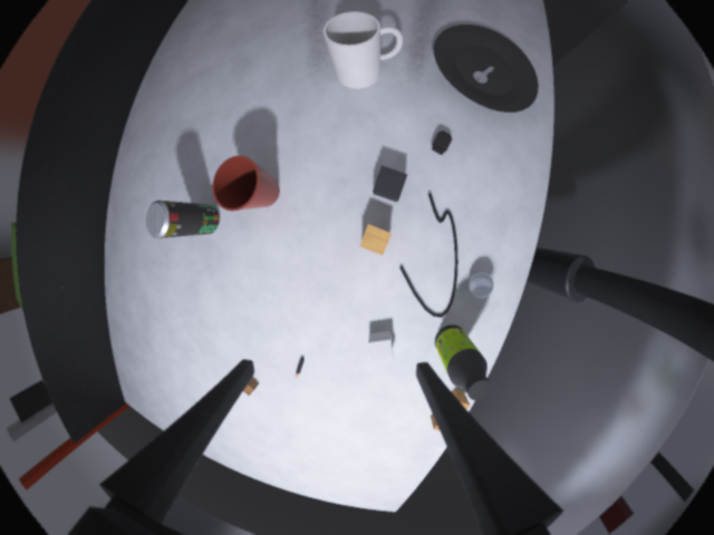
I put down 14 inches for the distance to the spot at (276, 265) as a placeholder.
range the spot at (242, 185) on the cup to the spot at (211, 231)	4 inches
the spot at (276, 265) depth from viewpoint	15.6 inches
